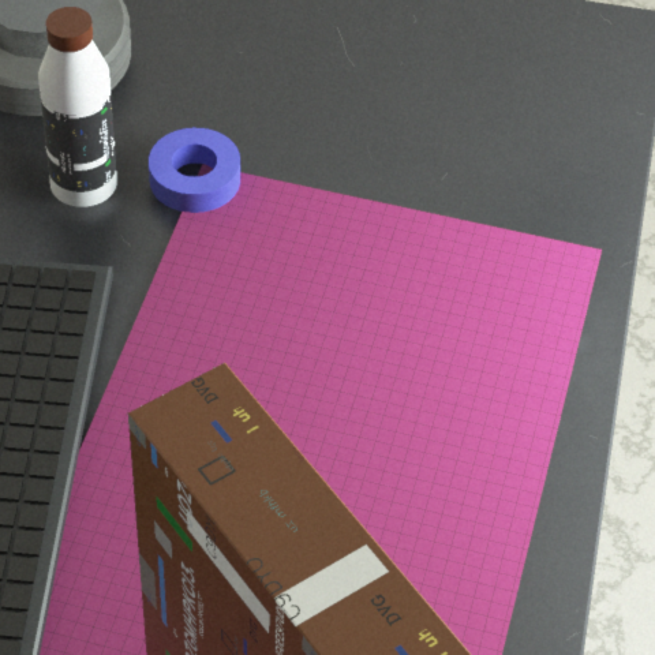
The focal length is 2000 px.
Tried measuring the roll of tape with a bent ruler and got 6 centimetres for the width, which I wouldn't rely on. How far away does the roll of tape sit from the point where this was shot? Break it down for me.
Real size ~ 6.3 cm
Opposite edges: (149, 170), (239, 170)
Size in the image = 239 - 149 = 90 px
Distance from the camera = focal length * real size / size in the image = 2000 * 6.3 / 90 = 140.0 cm
